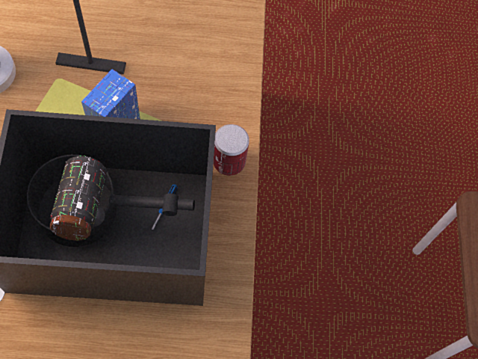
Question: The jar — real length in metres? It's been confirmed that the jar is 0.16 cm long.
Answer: It looks closer to 0.16 meters, so I'd double-check that 0.16 cm.

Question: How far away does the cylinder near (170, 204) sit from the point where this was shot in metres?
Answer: It's roughly 1.35 meters from the lens.

